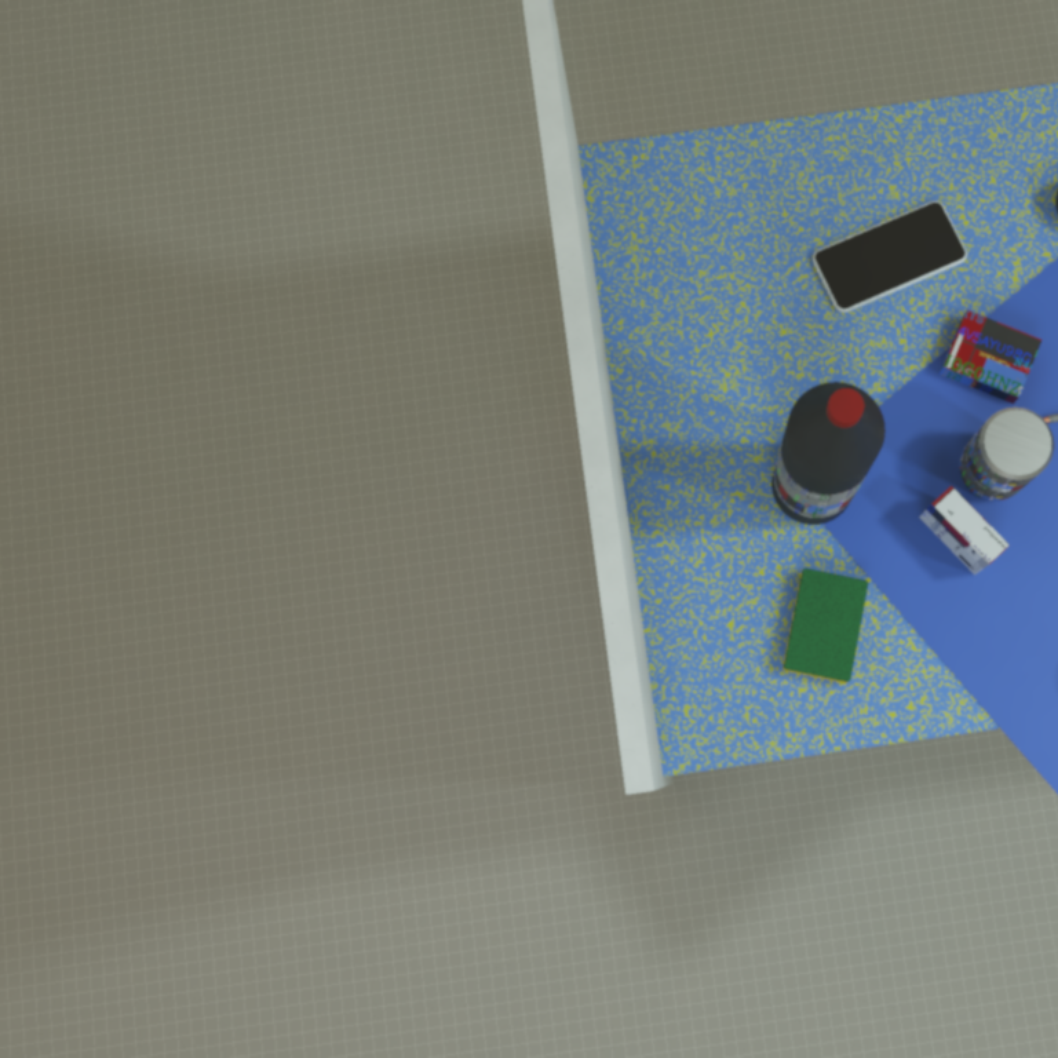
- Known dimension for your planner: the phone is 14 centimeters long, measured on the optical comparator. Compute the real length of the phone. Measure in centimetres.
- 14 centimeters
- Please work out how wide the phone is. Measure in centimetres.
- 7 centimeters
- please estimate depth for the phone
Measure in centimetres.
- 133 centimeters
